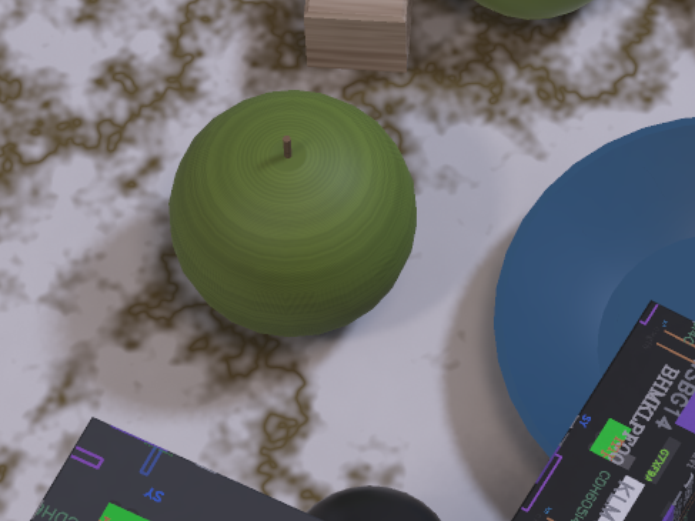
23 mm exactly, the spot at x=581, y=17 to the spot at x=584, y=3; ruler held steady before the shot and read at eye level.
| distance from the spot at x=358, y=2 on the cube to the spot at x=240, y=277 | 123 mm |
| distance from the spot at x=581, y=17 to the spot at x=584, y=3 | 23 mm |
